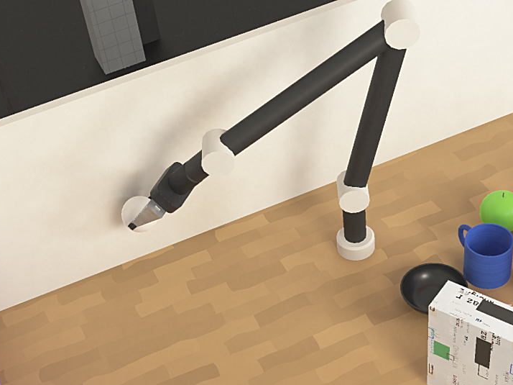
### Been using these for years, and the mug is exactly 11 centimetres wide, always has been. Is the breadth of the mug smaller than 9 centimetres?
no

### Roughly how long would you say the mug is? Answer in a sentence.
It's 16 centimetres long.

